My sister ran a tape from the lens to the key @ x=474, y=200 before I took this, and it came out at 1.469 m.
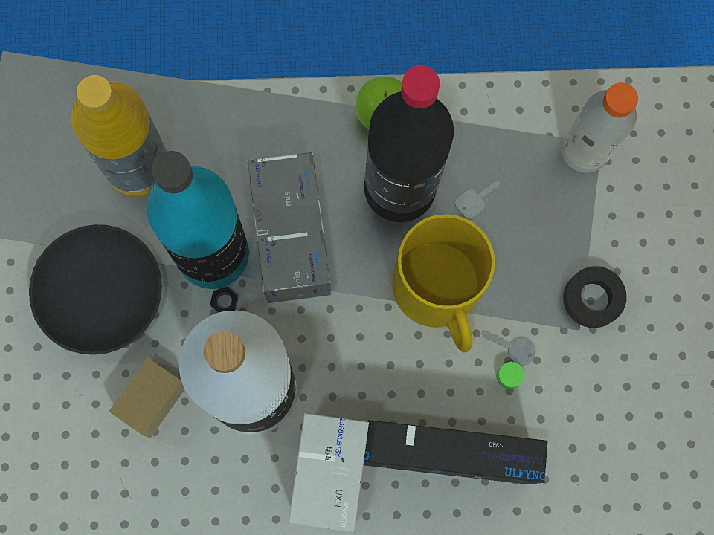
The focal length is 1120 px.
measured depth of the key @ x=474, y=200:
1.469 m
